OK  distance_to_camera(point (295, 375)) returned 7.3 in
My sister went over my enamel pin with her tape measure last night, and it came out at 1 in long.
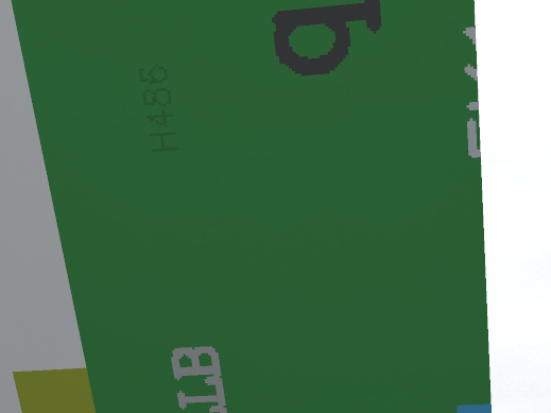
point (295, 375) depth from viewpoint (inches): 7.3
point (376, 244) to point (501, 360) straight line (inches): 6.4
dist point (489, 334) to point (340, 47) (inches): 7.5
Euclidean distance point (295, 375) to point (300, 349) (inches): 0.2
